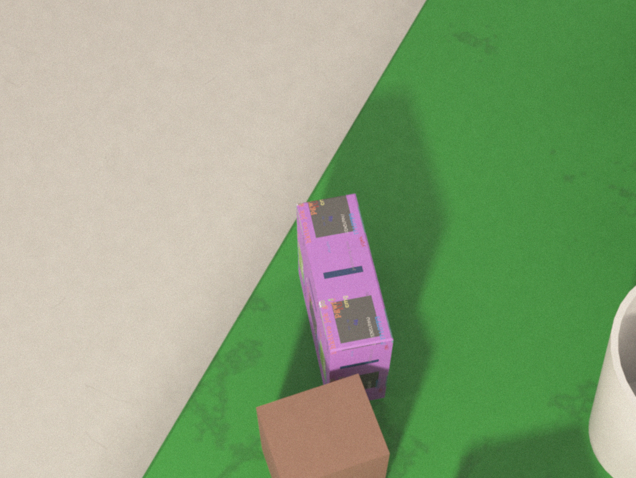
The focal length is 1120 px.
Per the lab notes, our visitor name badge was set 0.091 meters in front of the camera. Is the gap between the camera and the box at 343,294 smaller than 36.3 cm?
no

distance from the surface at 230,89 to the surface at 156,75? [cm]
10.6 cm

